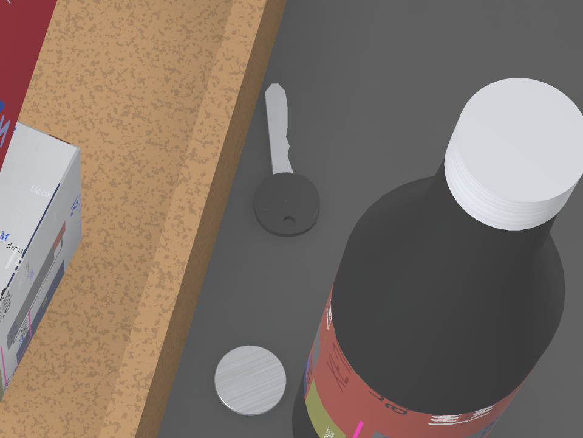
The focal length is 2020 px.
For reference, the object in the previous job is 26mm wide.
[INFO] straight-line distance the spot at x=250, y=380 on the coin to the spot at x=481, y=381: 153mm.
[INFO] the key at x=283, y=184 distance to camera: 684mm.
